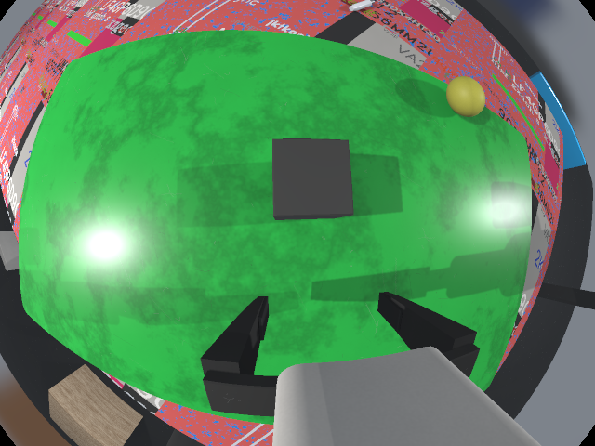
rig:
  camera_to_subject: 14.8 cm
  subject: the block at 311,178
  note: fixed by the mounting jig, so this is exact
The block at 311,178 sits 14.8 cm from the camera.
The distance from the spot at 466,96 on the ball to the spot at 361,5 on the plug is 20.5 cm.
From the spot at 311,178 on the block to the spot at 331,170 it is 1.5 cm.
